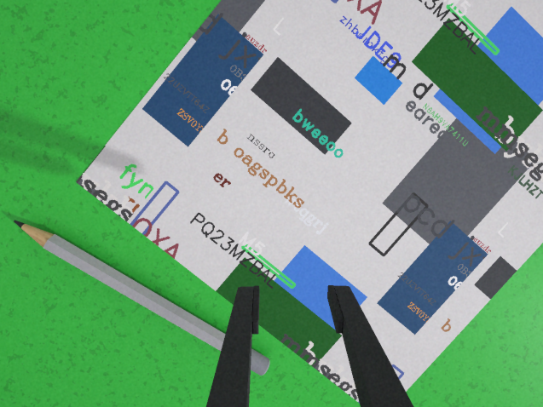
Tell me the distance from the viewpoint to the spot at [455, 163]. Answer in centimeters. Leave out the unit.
18.4
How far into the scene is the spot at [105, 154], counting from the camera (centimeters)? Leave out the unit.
17.6
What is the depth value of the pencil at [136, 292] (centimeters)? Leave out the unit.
17.7
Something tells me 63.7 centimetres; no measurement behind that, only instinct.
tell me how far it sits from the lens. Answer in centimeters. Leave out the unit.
17.7
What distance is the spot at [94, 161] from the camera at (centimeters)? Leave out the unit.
17.7
